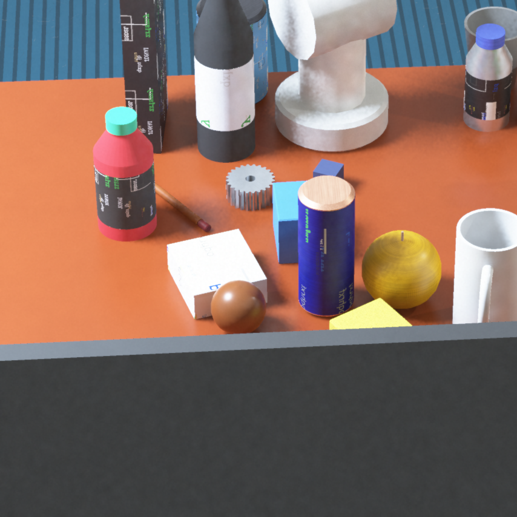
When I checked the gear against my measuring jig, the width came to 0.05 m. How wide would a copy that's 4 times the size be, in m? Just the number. 0.2
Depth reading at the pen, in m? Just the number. 2.65
